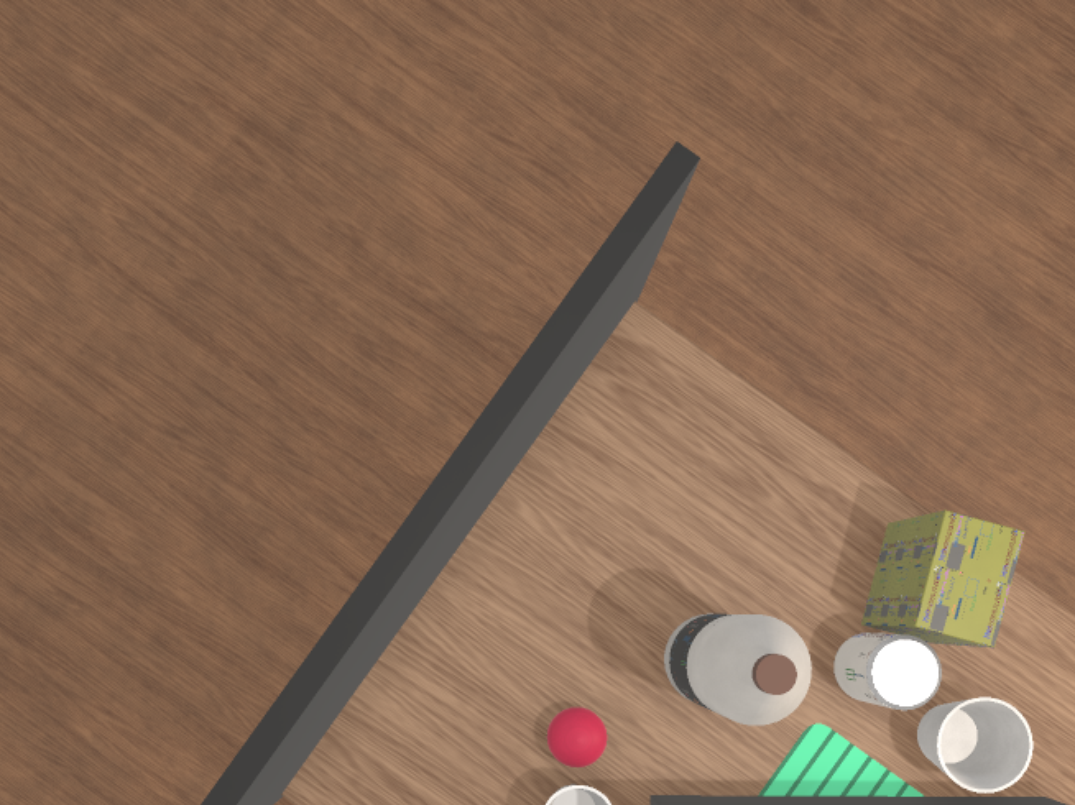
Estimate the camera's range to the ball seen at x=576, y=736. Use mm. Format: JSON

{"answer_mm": 1230}

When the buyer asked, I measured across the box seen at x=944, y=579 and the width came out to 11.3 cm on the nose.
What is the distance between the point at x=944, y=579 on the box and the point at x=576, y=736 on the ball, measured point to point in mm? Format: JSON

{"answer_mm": 361}

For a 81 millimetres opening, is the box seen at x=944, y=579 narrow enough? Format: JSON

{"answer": false}

